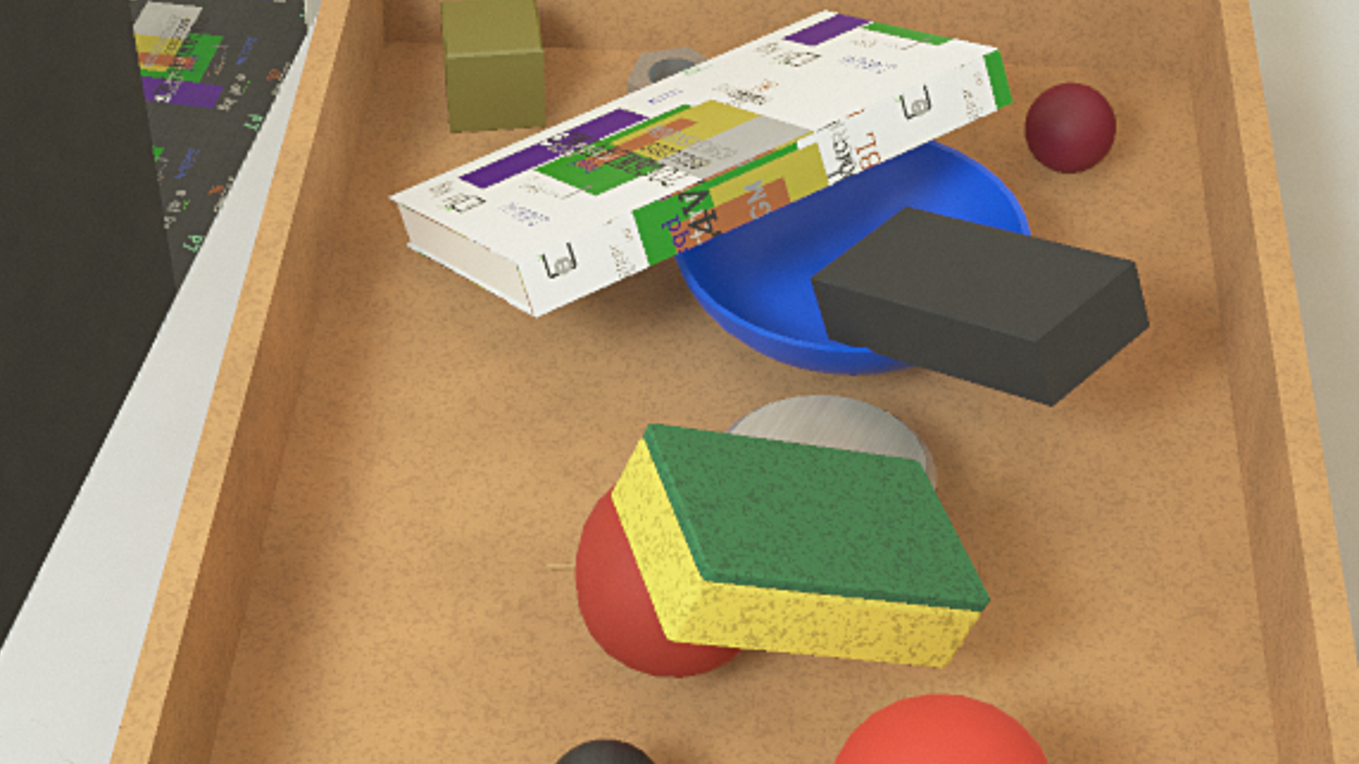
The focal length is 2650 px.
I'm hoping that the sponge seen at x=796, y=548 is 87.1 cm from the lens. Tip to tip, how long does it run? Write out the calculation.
Distance from the camera ≈ 89.0 cm
Edges: (625, 528), (969, 562)
Size in pixels = √((969 - 625)² + (562 - 528)²) = 346 px
Real size = distance from the camera × size in pixels / focal length = 89.0 × 346 / 2650 = 11.6 cm
